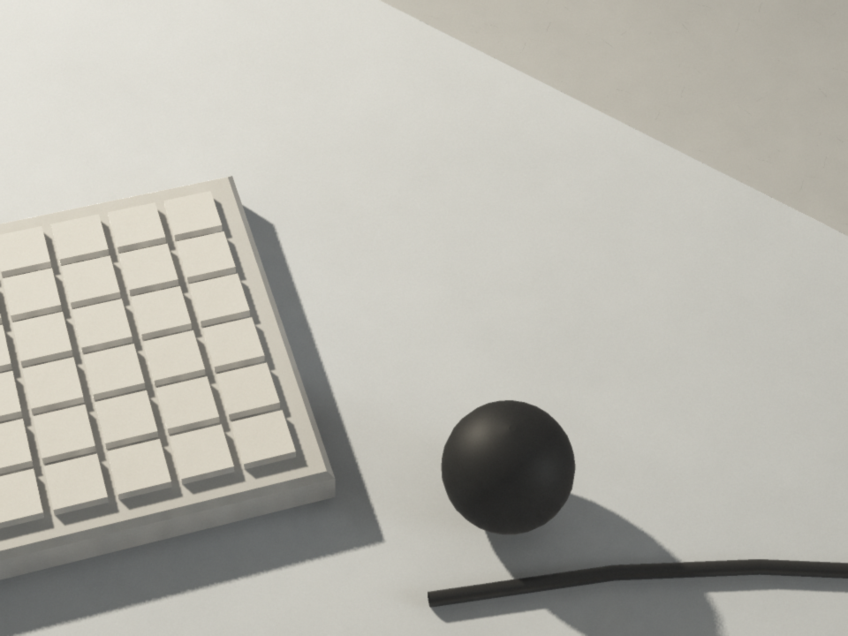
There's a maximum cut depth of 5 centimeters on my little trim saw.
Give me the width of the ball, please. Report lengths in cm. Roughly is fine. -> 4
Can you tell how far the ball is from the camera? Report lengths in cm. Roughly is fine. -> 51
